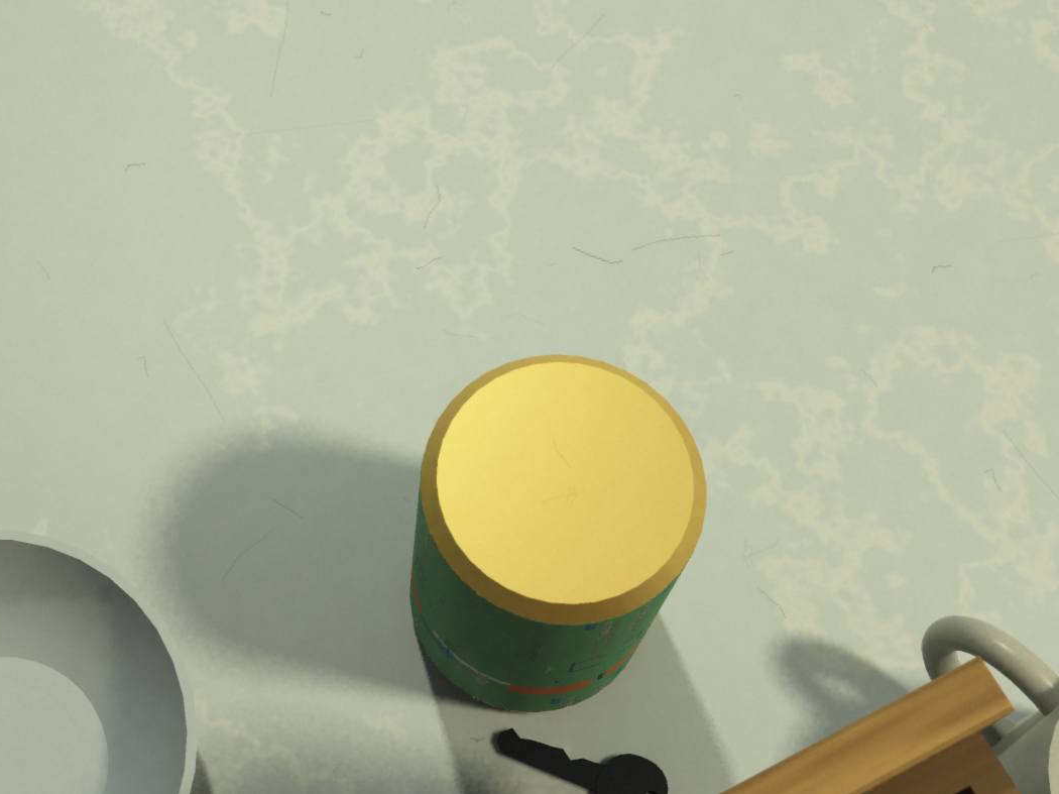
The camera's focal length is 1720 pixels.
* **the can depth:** 0.44 m
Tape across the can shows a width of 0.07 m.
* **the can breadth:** 0.07 m
